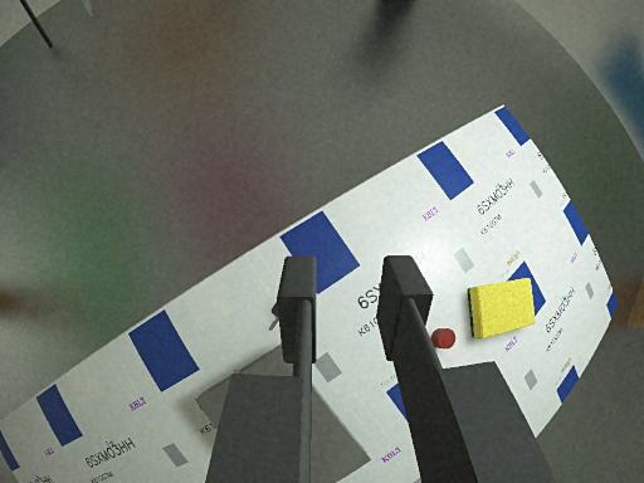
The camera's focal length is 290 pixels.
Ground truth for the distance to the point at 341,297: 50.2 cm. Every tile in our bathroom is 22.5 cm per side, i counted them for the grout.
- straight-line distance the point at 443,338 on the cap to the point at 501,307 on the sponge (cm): 14.2
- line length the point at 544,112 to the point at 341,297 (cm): 348.4
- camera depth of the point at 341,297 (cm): 50.2
